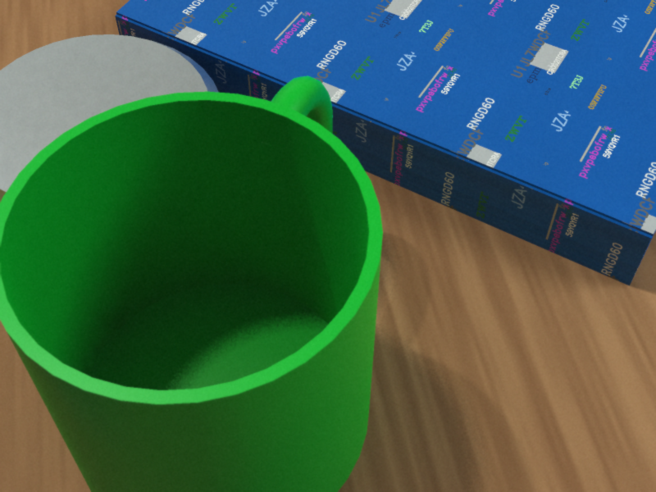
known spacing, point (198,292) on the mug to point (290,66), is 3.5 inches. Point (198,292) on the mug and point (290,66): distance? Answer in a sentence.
Between point (198,292) on the mug and point (290,66), the distance is 3.5 inches.
